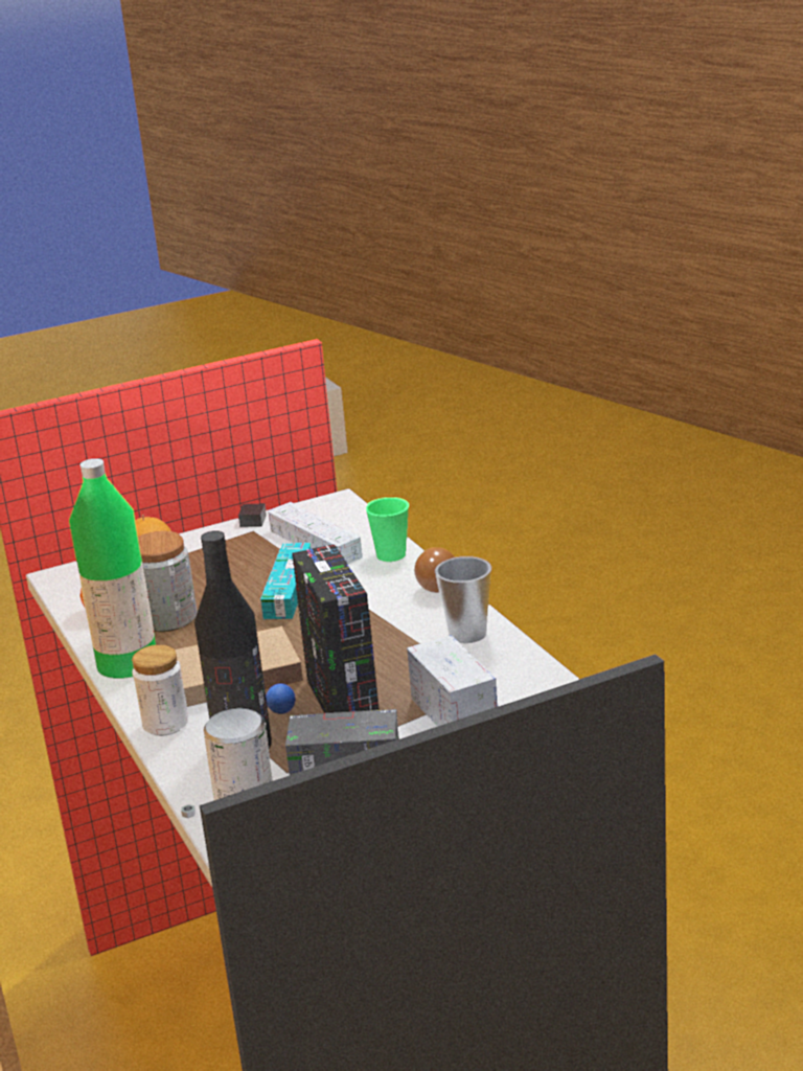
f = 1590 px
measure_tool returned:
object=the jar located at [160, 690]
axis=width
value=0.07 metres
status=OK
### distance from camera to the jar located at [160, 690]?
2.38 metres

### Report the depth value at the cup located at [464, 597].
2.55 metres

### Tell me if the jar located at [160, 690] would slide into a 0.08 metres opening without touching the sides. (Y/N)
Y

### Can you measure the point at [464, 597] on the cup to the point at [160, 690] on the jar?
0.51 metres

